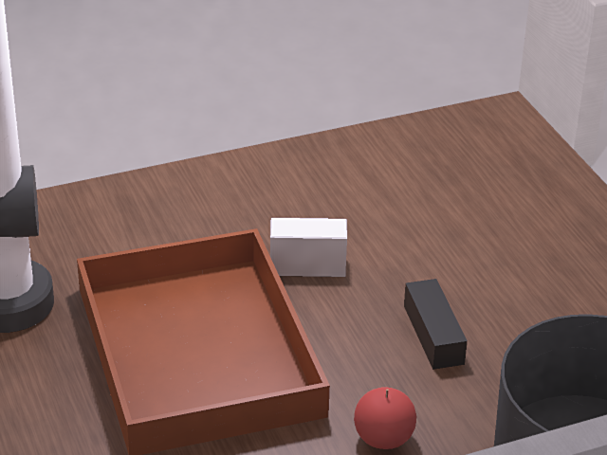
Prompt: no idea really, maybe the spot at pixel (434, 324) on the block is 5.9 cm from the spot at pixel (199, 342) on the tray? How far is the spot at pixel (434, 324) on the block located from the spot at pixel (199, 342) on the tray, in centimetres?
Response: 26.6 cm

